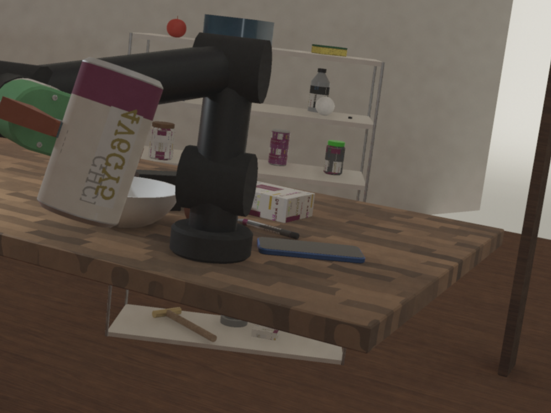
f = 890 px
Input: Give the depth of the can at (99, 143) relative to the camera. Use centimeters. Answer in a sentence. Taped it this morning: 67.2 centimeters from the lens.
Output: In camera coordinates, the can at (99, 143) has a depth of 67.2 centimeters.
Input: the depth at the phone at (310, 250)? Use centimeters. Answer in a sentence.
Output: The depth of the phone at (310, 250) is 118.8 centimeters.
